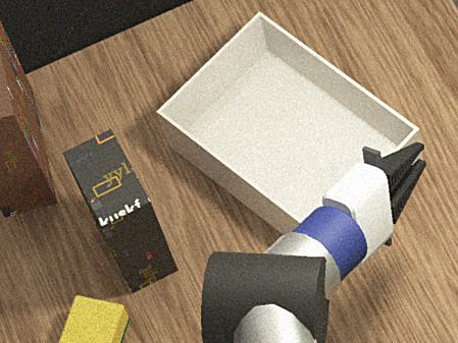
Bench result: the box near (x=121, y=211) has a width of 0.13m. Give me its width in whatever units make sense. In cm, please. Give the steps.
Real size = 13.0 cm, as given
There's nothing to calculate: the width is 13.0 cm.
